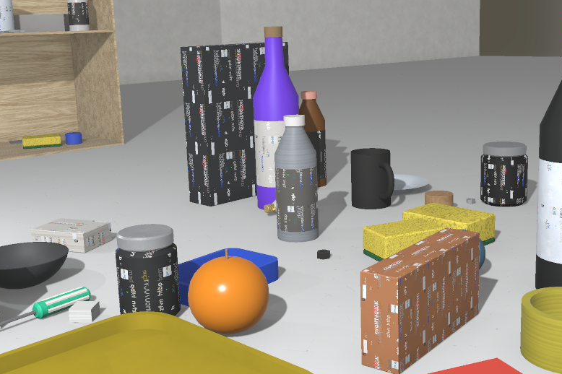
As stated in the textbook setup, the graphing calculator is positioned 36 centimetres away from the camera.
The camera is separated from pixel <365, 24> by 540.4 centimetres.
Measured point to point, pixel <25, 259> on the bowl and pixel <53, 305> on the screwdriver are 18.6 centimetres apart.
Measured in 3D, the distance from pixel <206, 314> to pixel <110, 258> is 33.8 centimetres.
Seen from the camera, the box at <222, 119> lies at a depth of 130 centimetres.
